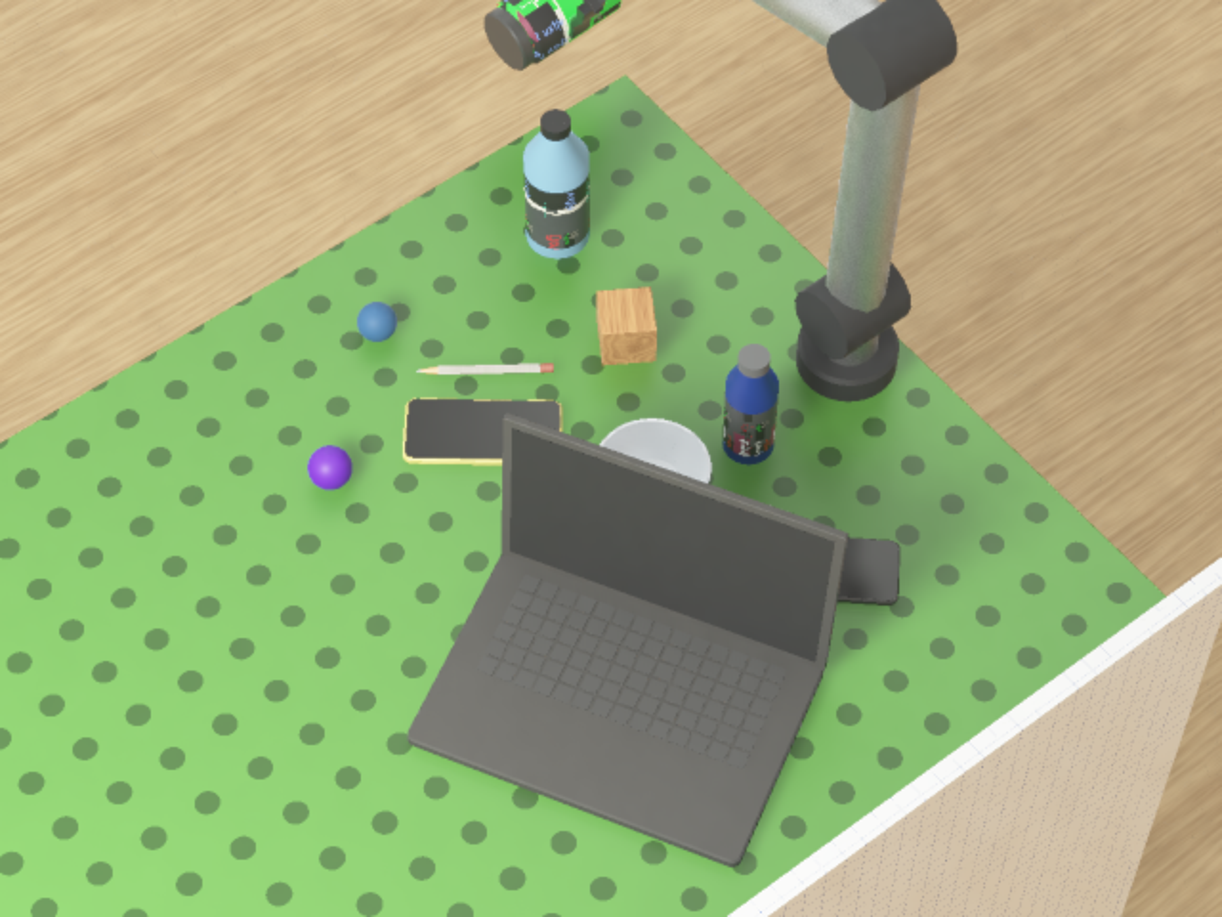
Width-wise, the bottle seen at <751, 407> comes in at 0.05 meters.
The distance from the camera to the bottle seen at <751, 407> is 2.74 meters.
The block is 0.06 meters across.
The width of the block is 0.06 meters.
